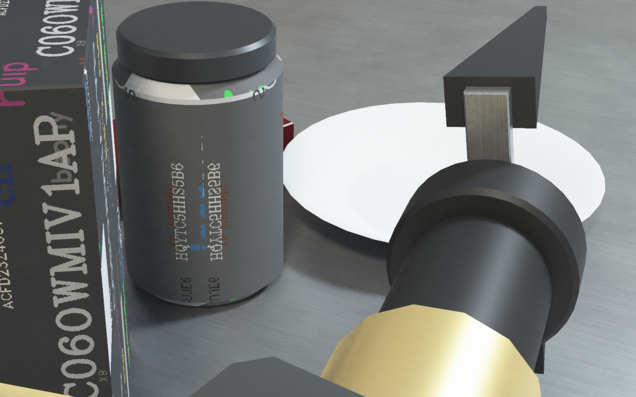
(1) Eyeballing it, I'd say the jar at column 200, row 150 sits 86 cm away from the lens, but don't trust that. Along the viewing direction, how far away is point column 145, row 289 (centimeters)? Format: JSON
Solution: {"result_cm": 56.9}
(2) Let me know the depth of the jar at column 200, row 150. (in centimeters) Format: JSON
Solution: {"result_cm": 52.1}
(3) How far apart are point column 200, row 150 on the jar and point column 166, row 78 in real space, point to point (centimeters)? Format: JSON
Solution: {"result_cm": 3.6}
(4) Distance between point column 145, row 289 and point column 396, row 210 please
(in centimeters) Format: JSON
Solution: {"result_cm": 15.8}
